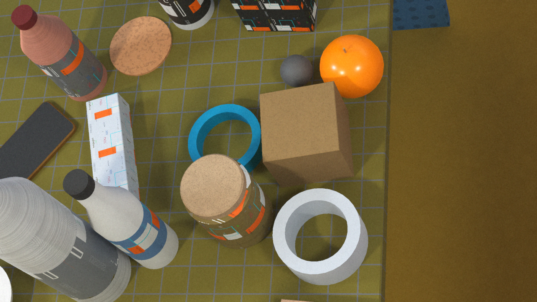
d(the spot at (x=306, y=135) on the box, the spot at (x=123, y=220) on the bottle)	23.6 cm
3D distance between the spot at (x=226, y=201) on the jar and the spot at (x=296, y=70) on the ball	22.8 cm
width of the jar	8.1 cm
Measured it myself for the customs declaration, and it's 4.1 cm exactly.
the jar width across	4.1 cm
